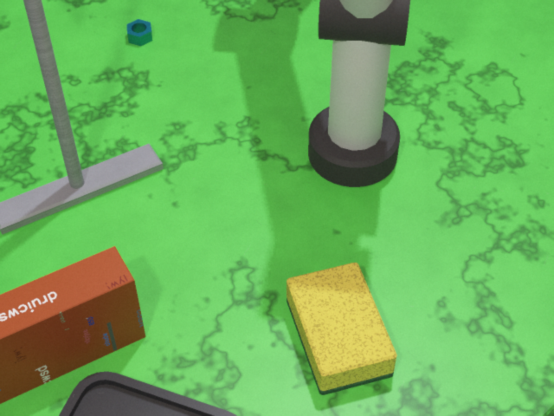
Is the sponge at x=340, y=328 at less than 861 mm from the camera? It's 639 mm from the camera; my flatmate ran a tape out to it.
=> Yes
